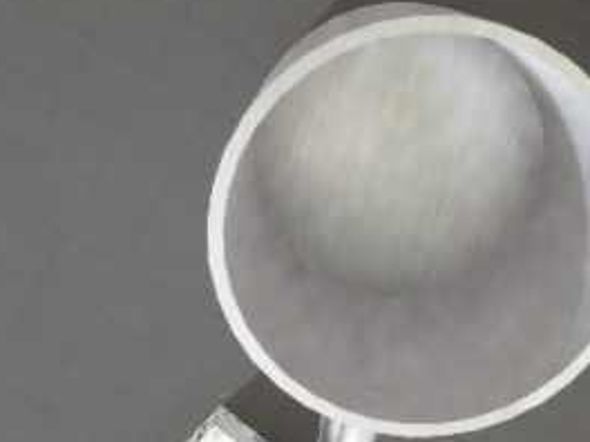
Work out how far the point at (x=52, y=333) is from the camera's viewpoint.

It's about 263 mm away.

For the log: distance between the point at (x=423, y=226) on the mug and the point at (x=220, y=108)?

Straight line: 70 mm.

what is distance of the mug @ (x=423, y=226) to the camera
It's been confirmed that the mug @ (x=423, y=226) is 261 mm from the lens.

It's 261 mm, as stated.

